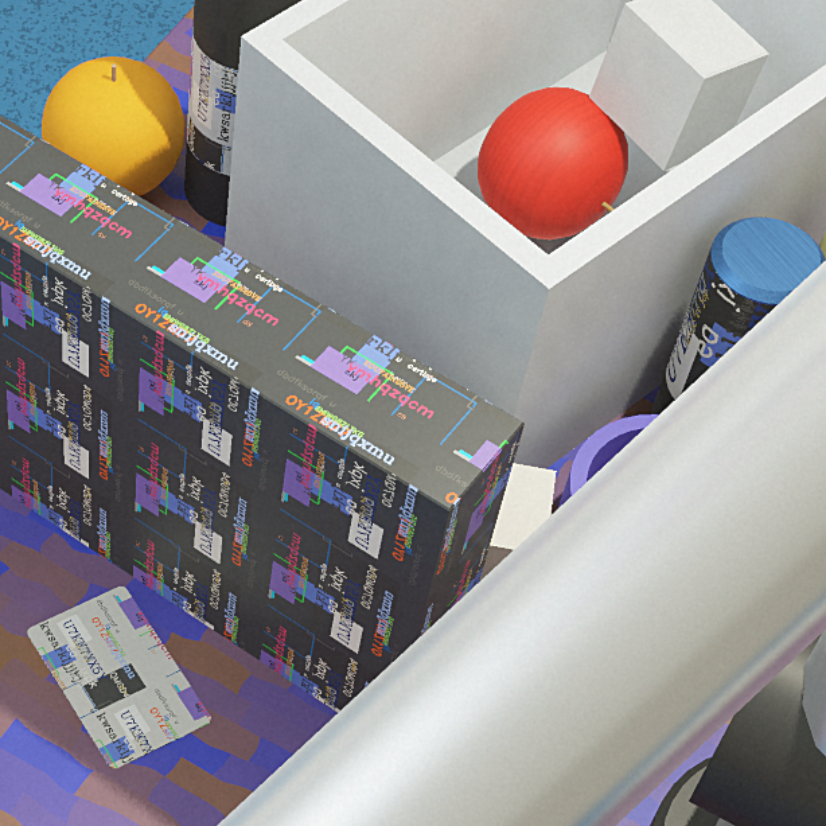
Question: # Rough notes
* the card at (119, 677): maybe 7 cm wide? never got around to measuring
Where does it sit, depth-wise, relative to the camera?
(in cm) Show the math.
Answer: Actual size: about 5.4 cm
Edge pixels: (71, 705), (165, 647)
Size in pixels = sqrt((165 - 71)^2 + (705 - 647)^2) = 110 px
Focal length: about 2110 px
Distance = focal length * actual size / size in pixels = 2110 * 5.4 / 110 = 103.6 cm
